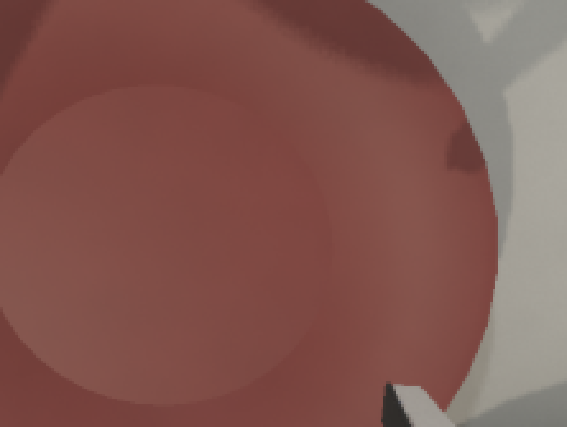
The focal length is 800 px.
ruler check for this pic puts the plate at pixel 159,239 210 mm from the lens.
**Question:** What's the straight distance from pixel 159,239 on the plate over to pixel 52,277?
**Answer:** 32 mm

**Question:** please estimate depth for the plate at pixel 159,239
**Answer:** 210 mm

